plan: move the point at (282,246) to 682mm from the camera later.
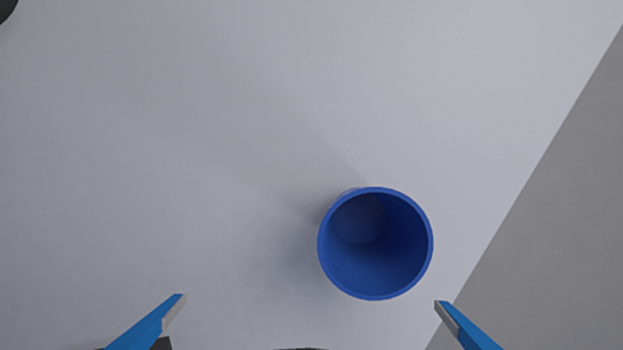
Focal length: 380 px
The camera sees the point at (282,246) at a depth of 305mm.
